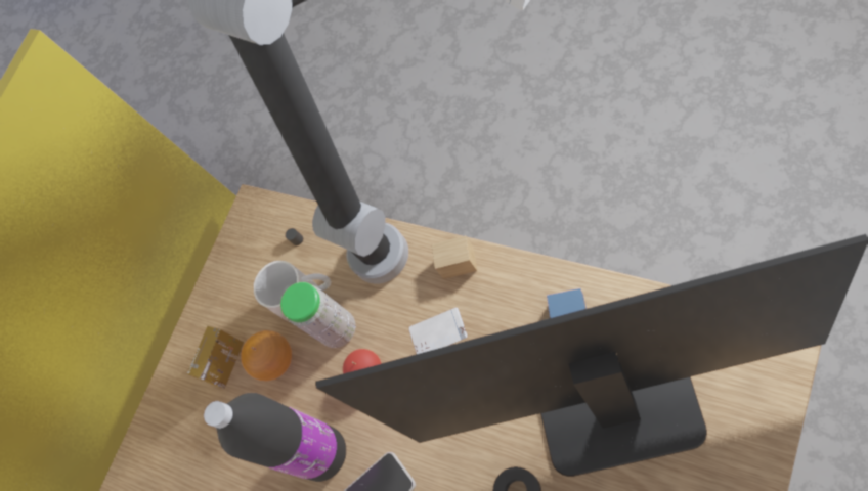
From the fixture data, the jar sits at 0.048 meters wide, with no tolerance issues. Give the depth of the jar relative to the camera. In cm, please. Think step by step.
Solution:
Physical span = 4.8 cm, as given
Edges: (307, 332), (329, 297)
Span in the image = sqrt((329 - 307)^2 + (332 - 297)^2) = 41 px
Focal length: about 810 px
Depth = focal length * physical span / span in the image = 810 * 4.8 / 41 = 94.8 cm
